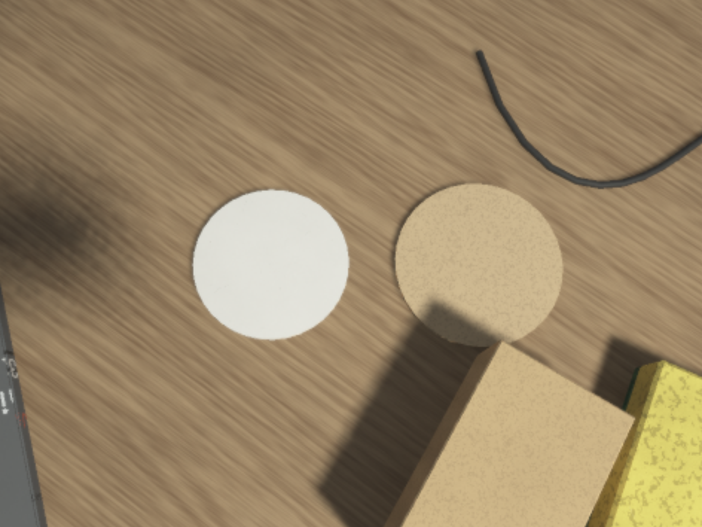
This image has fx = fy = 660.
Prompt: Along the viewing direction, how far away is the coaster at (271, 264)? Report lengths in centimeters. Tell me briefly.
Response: Around 36.4 cm.

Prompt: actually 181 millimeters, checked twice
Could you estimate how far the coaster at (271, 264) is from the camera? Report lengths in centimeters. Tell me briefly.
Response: That's 18.1 cm.

